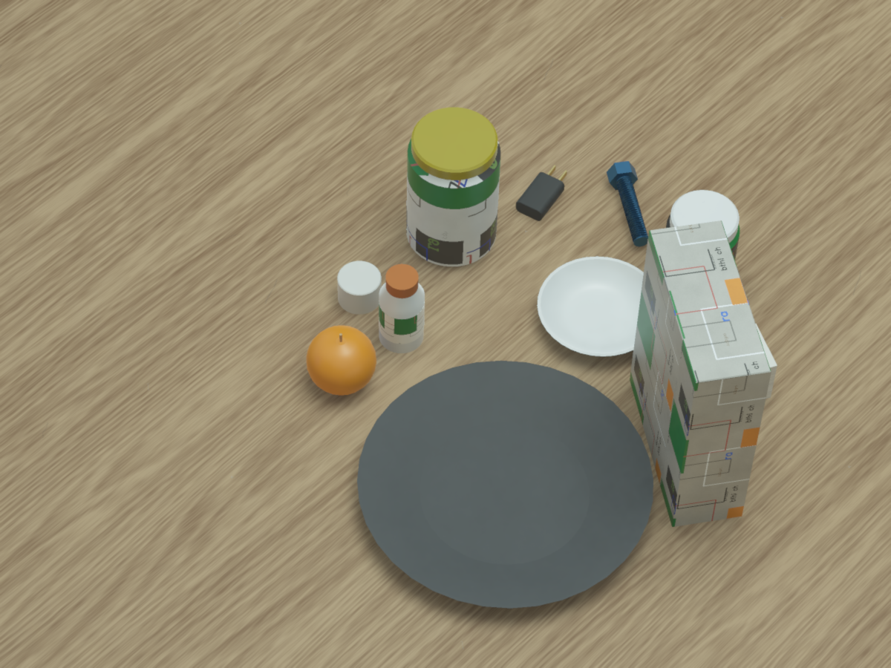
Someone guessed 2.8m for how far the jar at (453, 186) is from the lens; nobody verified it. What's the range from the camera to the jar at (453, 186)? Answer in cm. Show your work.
Real size ≈ 8.5 cm
Edge pixels: (407, 184), (498, 189)
Size in pixels = sqrt((498 - 407)^2 + (189 - 184)^2) = 91 px
Focal length ≈ 2640 px
Depth = focal length * real size / size in pixels = 2640 * 8.5 / 91 = 246.6 cm
